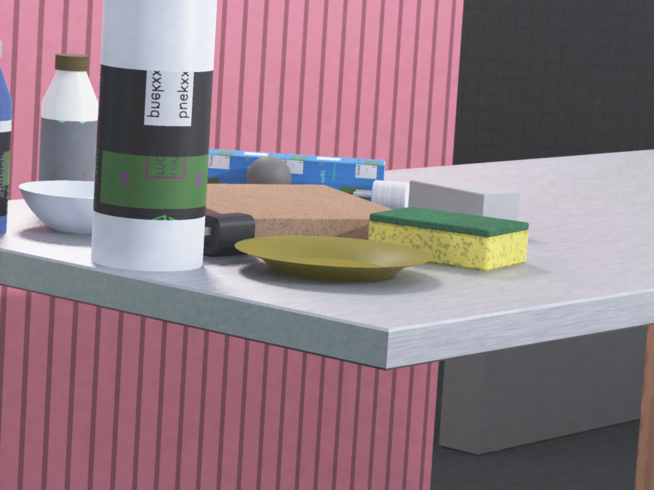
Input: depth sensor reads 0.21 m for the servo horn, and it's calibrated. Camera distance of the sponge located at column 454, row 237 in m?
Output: 2.1 metres.
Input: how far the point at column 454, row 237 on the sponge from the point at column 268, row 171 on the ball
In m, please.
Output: 0.36 metres.
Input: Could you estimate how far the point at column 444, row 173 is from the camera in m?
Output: 2.75 metres.
